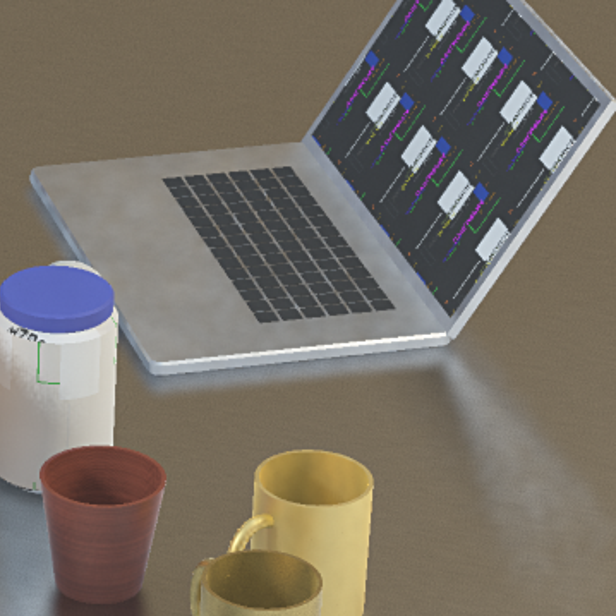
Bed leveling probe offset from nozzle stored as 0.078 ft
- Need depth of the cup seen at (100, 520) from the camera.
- 9.9 ft.
